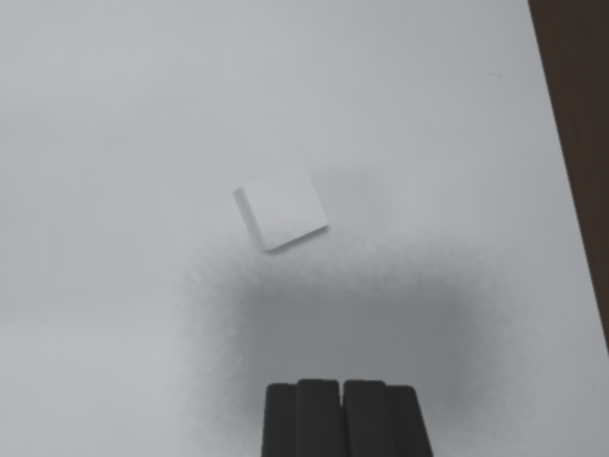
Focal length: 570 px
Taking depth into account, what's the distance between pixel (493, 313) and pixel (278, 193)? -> 129 mm
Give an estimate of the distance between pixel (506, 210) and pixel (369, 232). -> 73 mm
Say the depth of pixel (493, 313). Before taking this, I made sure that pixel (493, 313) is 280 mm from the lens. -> 280 mm
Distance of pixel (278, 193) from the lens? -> 224 mm
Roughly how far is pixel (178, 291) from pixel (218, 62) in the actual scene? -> 101 mm
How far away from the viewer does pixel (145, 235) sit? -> 236 mm
